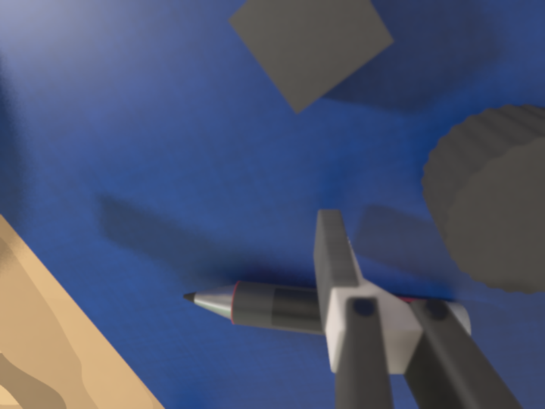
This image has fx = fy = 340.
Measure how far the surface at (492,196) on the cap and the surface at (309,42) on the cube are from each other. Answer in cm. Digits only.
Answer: 5.2
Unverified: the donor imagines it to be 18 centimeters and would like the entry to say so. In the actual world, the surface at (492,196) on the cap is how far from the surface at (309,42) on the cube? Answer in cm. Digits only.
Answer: 5.2
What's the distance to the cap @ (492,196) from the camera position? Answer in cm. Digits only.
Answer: 7.4
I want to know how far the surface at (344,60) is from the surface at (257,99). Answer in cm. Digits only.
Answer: 3.6
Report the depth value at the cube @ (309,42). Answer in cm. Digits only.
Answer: 6.9
